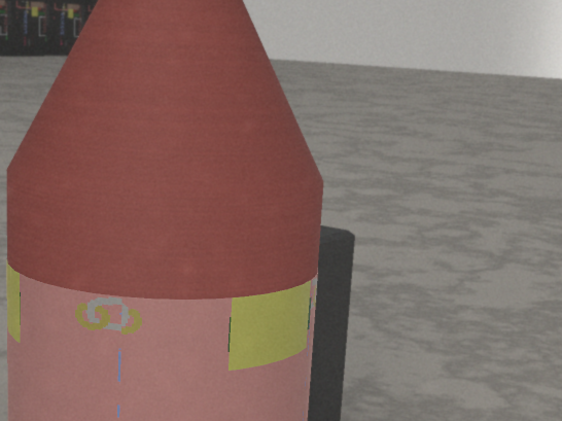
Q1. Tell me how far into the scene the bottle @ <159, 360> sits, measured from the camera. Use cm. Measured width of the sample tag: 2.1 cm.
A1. about 19 cm

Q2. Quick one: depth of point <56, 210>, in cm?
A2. about 19.1 cm

